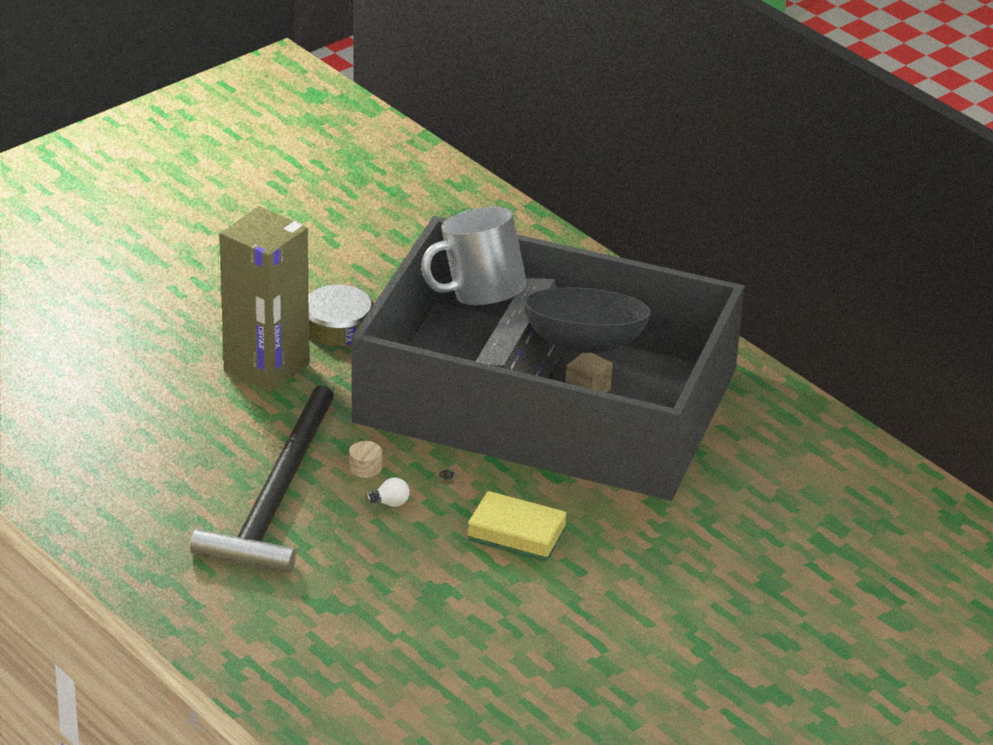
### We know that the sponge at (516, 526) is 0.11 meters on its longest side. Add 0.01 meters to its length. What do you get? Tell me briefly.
That comes to 0.12 meters.

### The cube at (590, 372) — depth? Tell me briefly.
It's 3.84 meters away.

